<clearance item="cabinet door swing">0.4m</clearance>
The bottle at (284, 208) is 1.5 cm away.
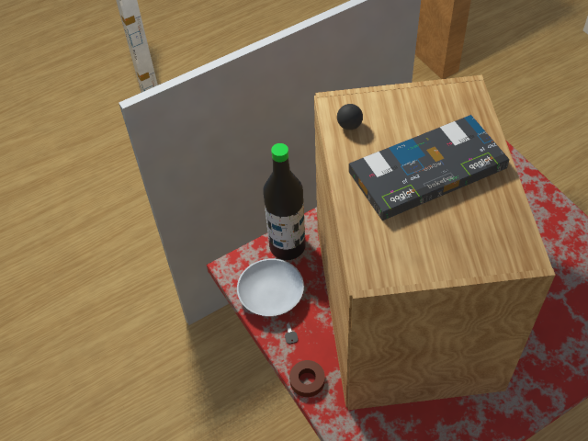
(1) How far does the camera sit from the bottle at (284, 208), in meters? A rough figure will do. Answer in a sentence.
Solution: Roughly 1.5m. The 1.5 cm figure must have the wrong number or unit.
